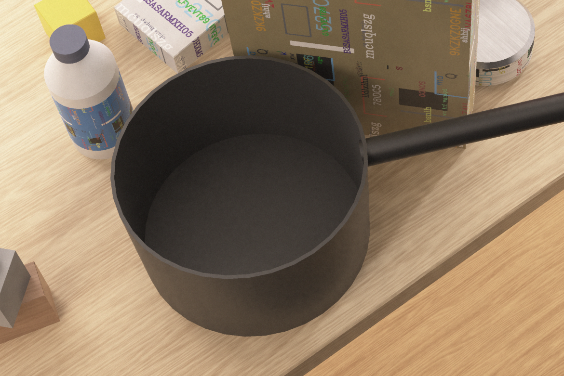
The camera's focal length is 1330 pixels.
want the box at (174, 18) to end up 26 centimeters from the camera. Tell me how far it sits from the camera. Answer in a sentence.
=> Measured from the camera, the box at (174, 18) is 120.8 centimeters away.
